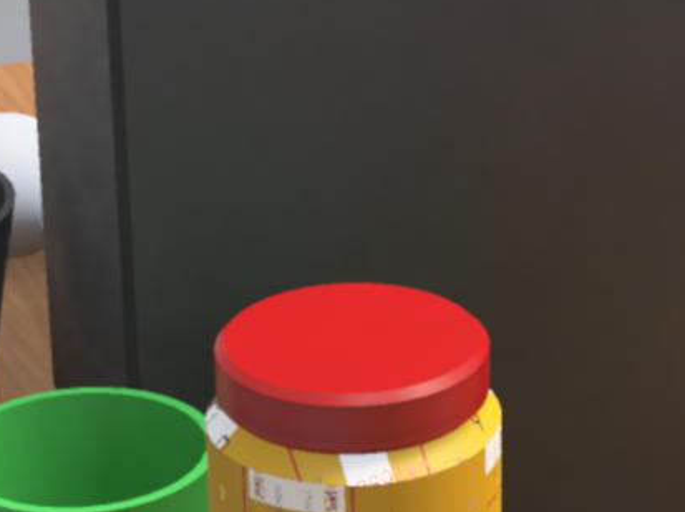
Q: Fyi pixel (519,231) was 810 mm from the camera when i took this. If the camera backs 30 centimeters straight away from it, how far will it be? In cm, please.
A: 111 centimeters
